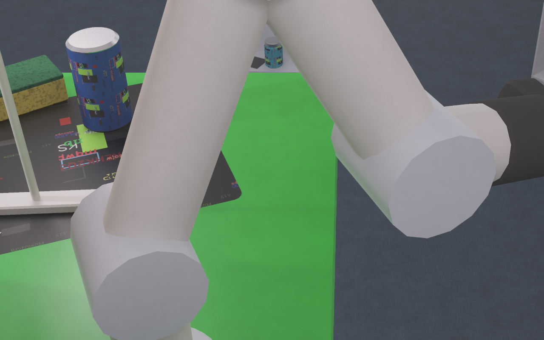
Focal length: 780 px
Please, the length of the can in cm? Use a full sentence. The longest visible dimension of the can is 13.3 cm.
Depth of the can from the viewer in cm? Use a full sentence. The camera sees the can at a depth of 96.8 cm.
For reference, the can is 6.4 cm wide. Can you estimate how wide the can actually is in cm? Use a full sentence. The physical width of the can comes out to 6.4 cm.
